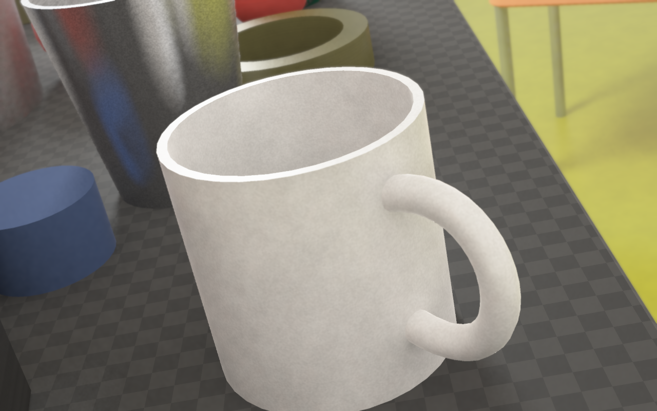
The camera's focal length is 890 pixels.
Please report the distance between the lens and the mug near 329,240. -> The camera is 22.9 centimetres from the mug near 329,240.
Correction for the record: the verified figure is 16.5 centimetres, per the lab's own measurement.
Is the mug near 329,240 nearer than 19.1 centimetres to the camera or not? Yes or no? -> yes
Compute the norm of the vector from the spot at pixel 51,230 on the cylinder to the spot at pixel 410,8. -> Straight line: 24.2 centimetres.
